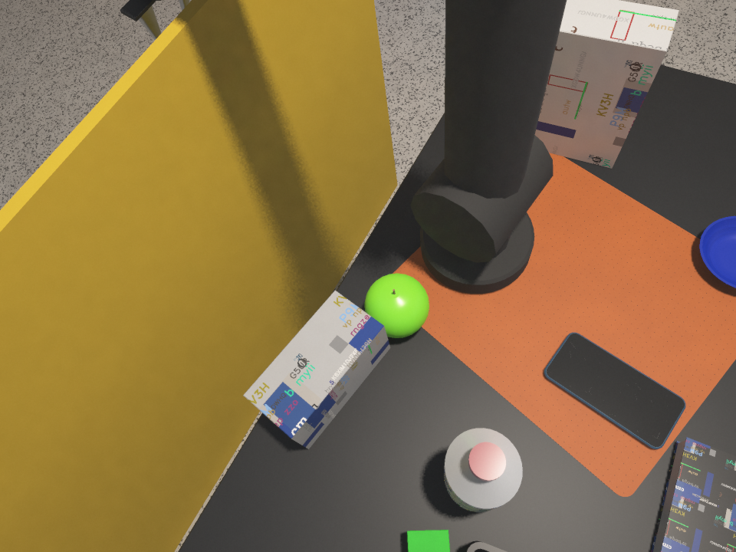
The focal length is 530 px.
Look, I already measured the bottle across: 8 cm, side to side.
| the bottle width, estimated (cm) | 8 |
